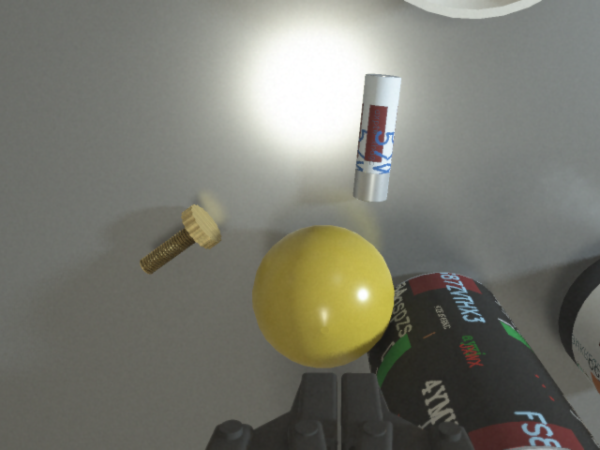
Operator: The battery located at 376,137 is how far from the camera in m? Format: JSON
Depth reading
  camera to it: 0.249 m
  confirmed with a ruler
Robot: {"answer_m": 0.249}
